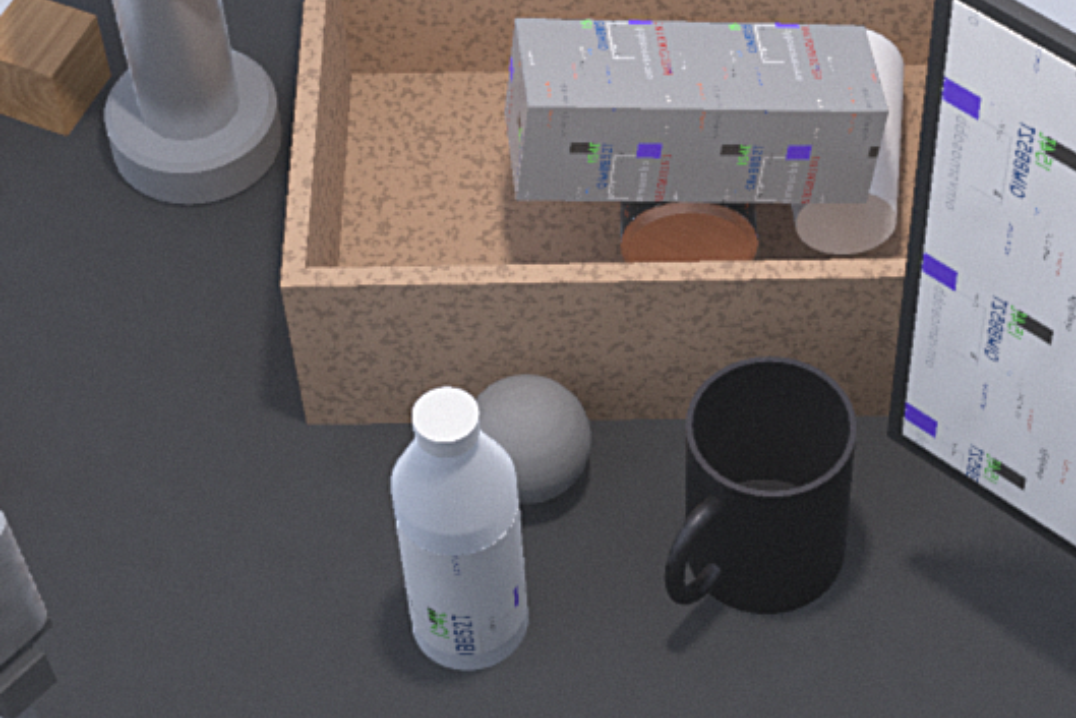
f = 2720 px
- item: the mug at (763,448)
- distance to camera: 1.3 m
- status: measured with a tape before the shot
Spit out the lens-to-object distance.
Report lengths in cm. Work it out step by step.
Depth: about 130.0 cm (as stated)
Answer: 130.0 cm
